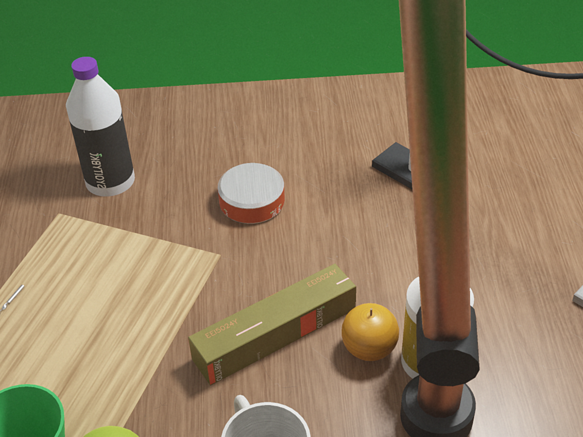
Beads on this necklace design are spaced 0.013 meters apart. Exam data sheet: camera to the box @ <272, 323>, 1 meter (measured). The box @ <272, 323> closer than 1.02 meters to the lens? yes
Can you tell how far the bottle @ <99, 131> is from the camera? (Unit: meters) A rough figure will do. 1.13 meters
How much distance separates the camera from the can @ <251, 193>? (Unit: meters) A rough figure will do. 1.15 meters
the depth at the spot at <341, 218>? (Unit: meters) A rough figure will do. 1.17 meters
